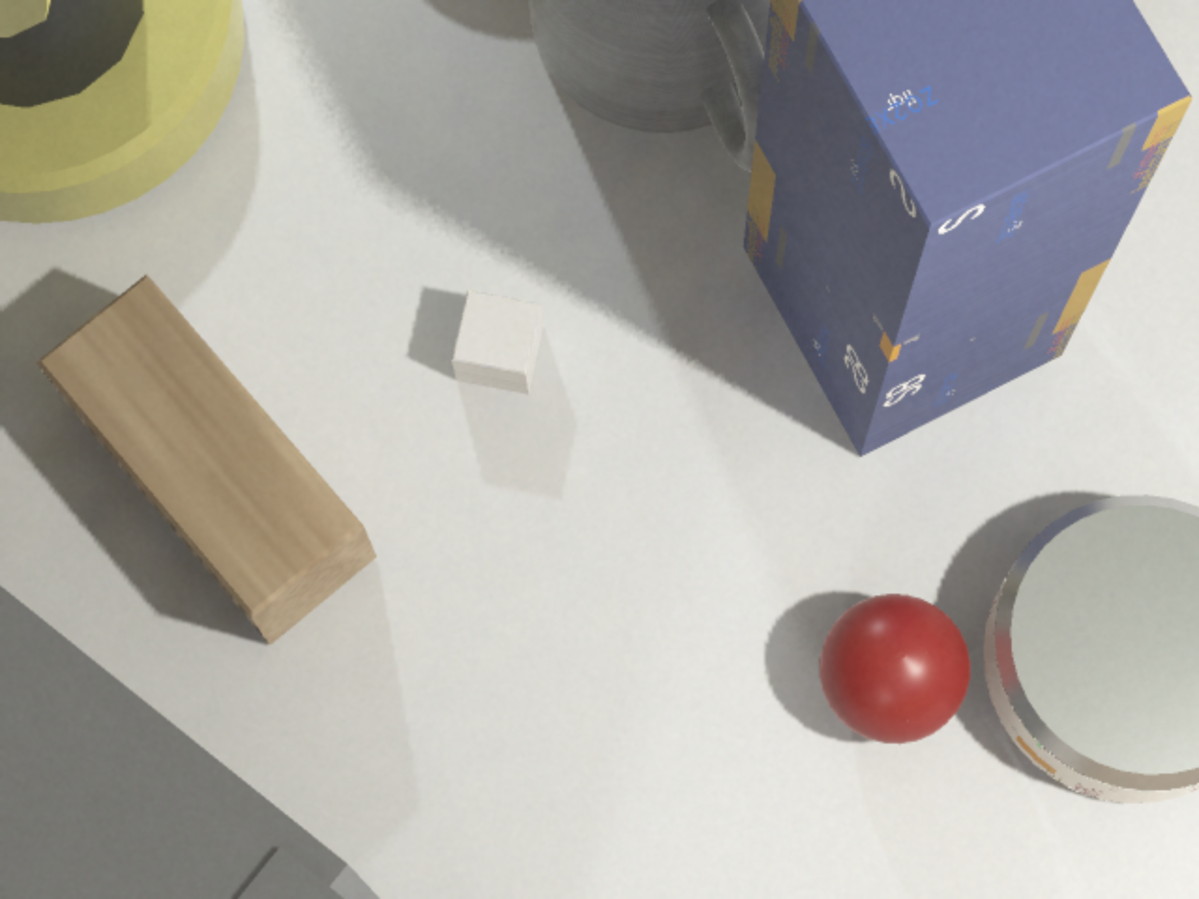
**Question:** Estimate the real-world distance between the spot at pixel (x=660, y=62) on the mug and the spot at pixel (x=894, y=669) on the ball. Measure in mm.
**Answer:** 188 millimeters.

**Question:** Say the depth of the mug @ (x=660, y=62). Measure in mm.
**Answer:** 803 millimeters.

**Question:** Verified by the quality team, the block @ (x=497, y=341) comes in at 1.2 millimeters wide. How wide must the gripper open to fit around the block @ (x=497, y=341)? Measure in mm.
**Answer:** Roughly 24 millimeters. The 1.2 millimeters figure must have the wrong number or unit.

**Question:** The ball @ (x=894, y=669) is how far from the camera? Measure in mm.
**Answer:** 770 millimeters.

